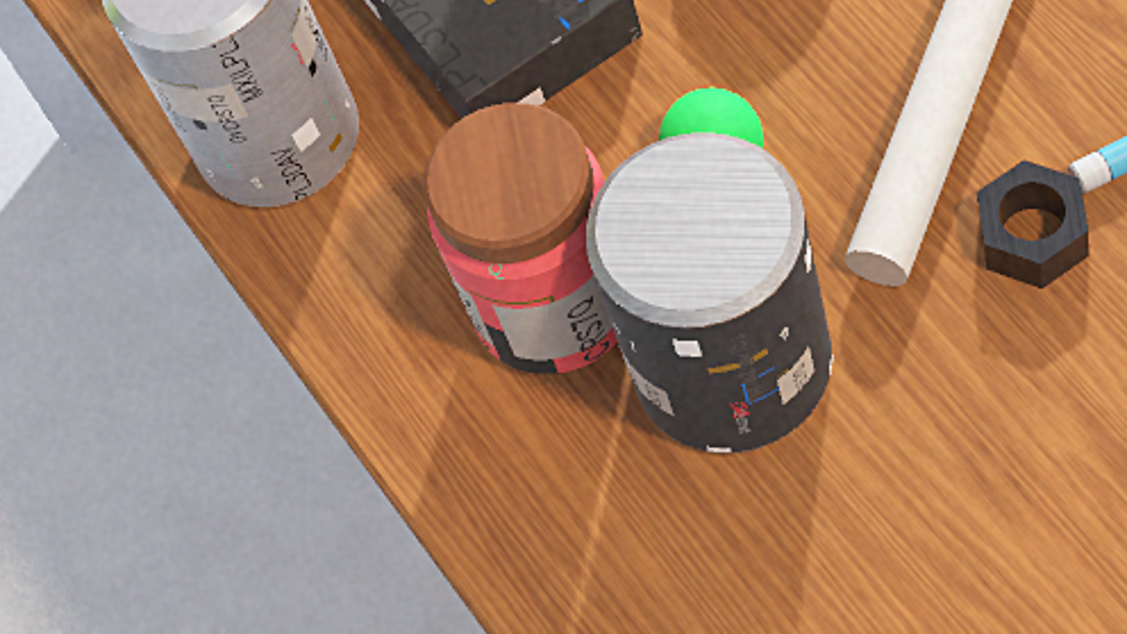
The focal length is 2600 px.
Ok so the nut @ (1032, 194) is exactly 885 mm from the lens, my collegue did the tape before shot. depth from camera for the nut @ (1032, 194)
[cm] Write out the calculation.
Depth = 88.5 cm (given)
No estimate is needed, so the answer is 88.5 cm.
